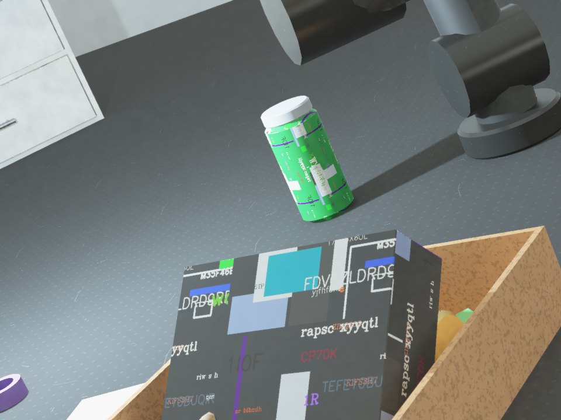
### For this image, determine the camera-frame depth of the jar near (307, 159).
153 cm

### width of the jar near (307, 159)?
7 cm

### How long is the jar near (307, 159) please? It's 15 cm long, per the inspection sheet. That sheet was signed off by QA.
15 cm

